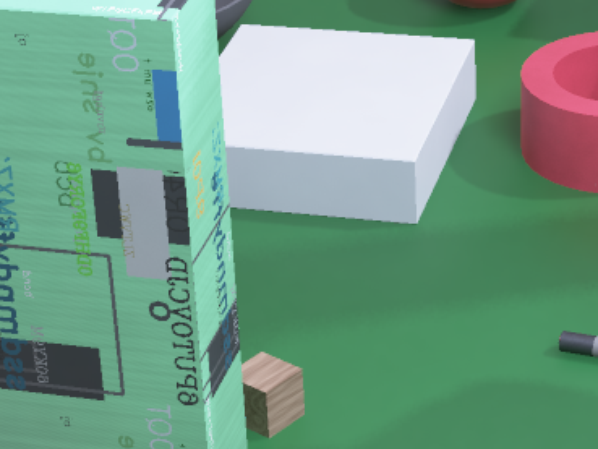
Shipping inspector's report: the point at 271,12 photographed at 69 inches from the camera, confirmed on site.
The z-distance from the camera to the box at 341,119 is 59 inches.
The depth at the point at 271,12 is 69 inches.
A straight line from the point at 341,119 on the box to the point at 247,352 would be 8 inches long.
